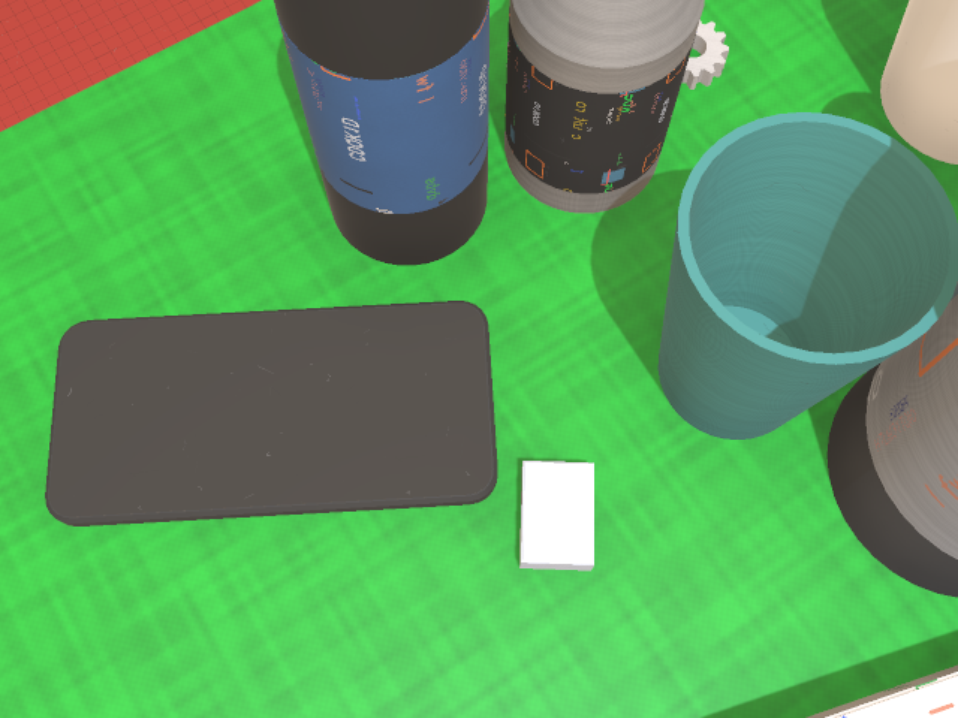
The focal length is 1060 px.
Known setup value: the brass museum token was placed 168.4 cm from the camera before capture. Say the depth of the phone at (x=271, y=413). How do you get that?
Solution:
Actual size ≈ 7.3 cm
Opposite edges: (261, 311), (273, 514)
Apparent size = √((273 − 261)² + (514 − 311)²) = 203 px
Distance from the camera = focal length × actual size ÷ apparent size = 1060 × 7.3 ÷ 203 = 38.1 cm
